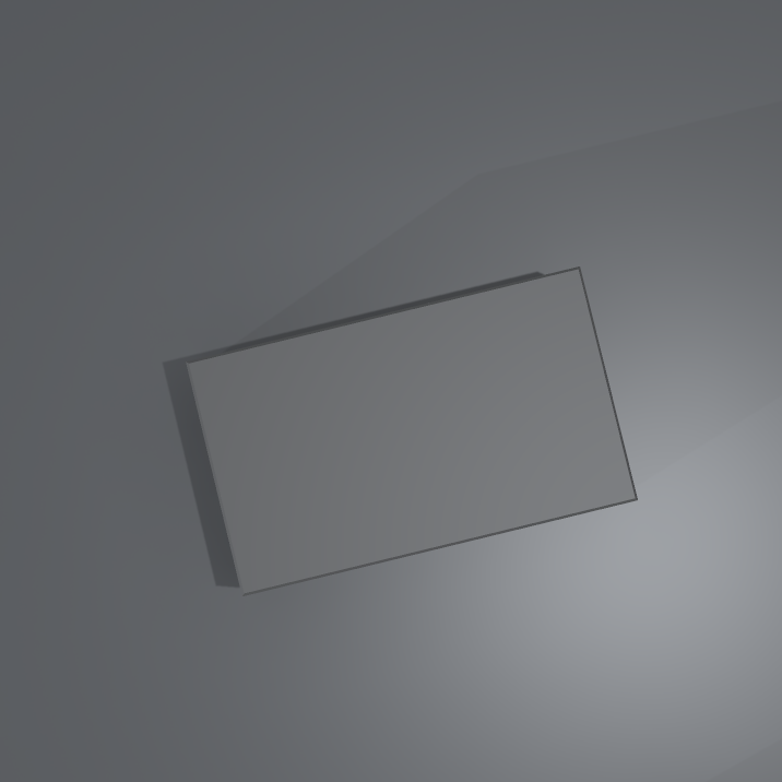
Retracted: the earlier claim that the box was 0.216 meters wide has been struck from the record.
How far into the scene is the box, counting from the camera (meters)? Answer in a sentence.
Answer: The depth at the box is 0.56 meters.
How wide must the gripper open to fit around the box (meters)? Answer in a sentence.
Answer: Width-wise, the box comes in at 0.07 meters.
